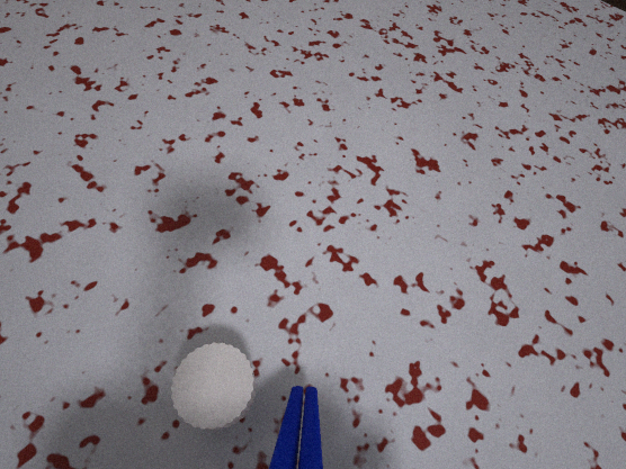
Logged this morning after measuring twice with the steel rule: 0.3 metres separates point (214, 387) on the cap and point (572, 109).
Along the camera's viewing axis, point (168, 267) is 0.17 metres out.
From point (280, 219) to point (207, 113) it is 0.09 metres.
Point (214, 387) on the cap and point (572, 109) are 0.3 metres apart.
